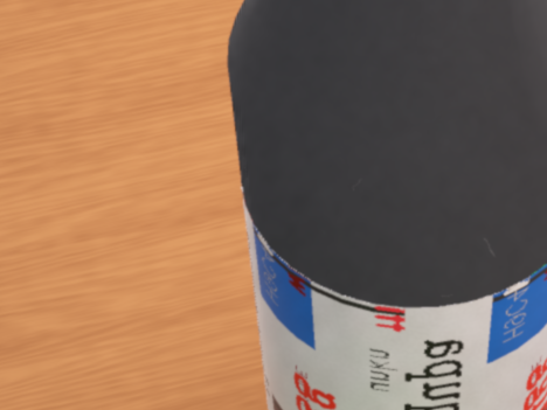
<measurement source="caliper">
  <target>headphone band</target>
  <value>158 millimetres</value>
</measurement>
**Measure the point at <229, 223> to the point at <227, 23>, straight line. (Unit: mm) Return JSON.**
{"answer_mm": 96}

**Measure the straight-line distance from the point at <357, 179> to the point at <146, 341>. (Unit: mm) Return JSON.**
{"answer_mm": 220}

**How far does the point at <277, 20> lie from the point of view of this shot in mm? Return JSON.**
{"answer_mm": 283}

